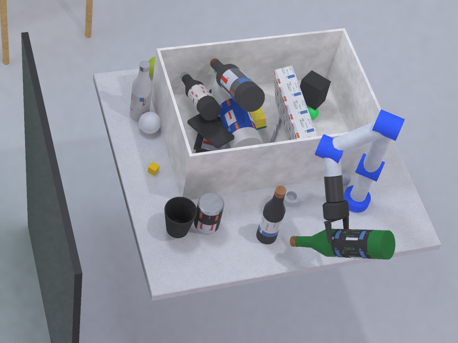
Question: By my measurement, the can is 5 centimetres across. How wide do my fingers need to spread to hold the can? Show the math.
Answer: Actual size = 5.0 cm (given)
No estimate is needed, so the answer is 5.0 cm.
